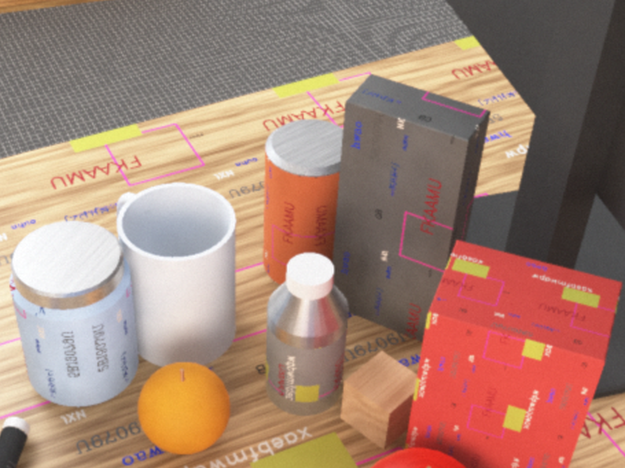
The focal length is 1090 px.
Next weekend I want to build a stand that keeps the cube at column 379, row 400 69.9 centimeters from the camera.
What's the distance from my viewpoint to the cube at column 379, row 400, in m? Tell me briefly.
0.718 m, roughly.

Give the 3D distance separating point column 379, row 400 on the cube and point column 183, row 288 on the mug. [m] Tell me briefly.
Around 0.15 m, point to point.

